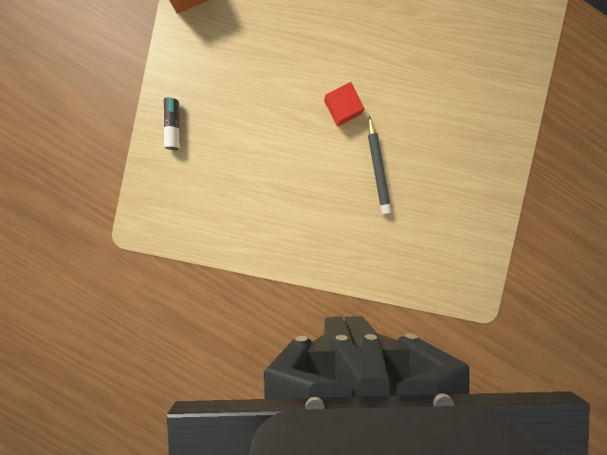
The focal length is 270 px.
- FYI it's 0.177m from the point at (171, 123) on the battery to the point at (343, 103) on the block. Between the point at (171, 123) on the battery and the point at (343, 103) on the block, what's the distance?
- 0.177m
